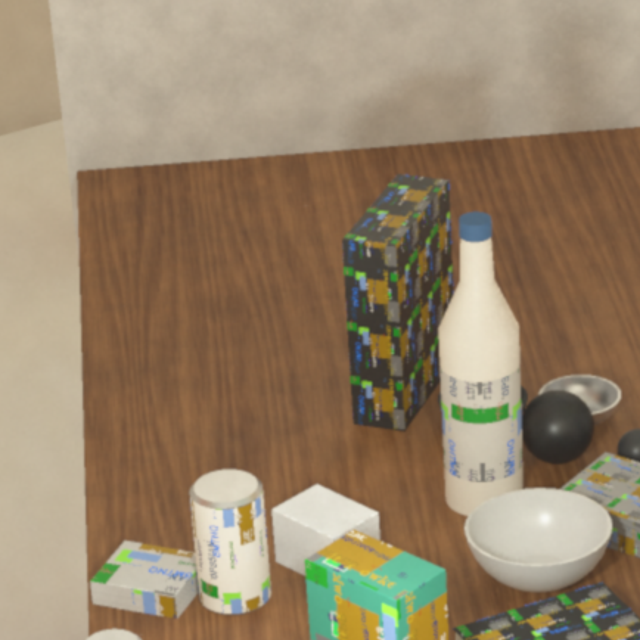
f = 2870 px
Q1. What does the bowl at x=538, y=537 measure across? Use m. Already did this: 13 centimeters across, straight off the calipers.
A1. 0.13m

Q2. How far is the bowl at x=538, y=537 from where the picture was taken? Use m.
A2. 2.71m

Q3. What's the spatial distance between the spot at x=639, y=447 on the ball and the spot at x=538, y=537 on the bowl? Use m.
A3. 0.16m

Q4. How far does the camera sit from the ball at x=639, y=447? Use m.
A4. 2.8m

